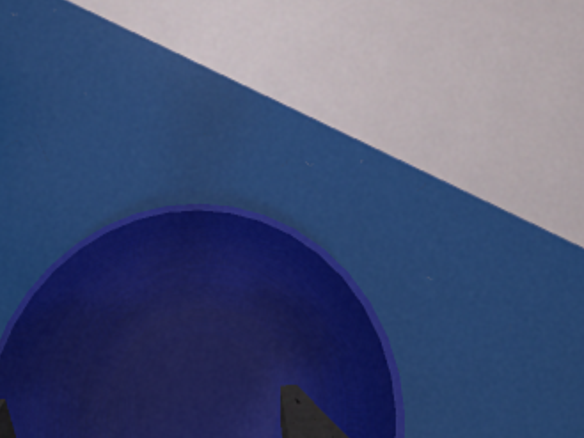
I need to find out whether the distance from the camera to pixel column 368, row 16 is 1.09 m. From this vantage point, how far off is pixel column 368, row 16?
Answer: 1.102 m
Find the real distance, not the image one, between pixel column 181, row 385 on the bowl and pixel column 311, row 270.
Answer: 0.082 m
